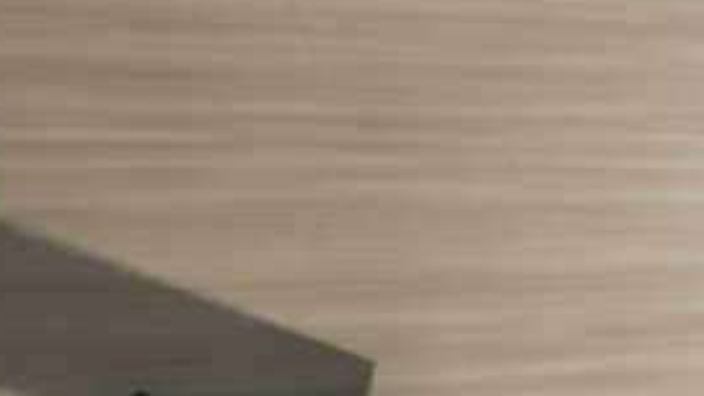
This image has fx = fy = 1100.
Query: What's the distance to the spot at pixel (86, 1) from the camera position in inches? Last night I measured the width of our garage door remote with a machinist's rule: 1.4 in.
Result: Estimated at 5.9 in.
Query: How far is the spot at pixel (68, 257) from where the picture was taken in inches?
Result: The camera is 6.6 in from the spot at pixel (68, 257).
